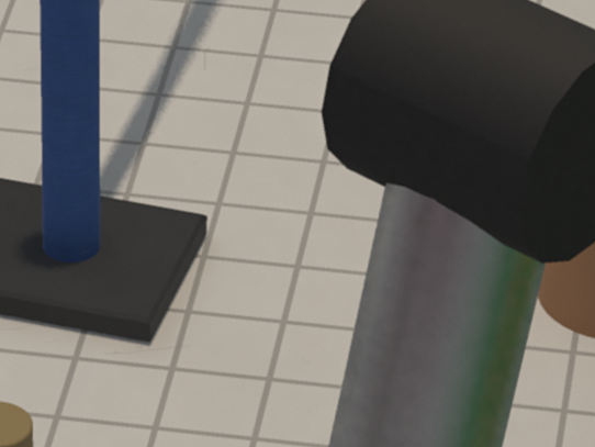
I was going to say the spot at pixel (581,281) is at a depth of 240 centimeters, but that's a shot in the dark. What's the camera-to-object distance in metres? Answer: 2.05 meters
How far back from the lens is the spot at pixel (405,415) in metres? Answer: 1.52 meters
